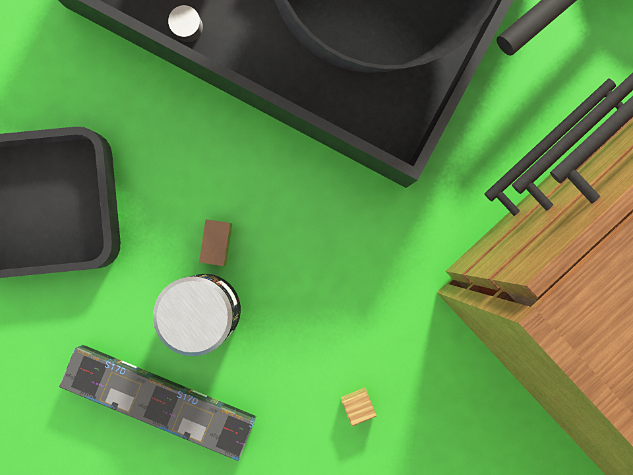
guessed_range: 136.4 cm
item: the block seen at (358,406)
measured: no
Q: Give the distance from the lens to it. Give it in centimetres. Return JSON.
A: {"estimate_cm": 100.3}
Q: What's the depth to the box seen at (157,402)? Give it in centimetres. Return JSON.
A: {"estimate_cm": 99.9}
